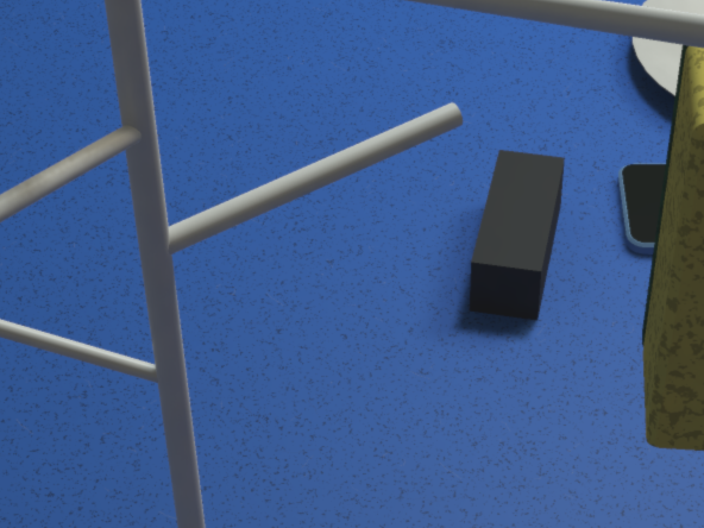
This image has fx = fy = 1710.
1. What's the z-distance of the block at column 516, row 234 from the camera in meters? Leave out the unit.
0.919
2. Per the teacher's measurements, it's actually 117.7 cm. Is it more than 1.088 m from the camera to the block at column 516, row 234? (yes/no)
yes
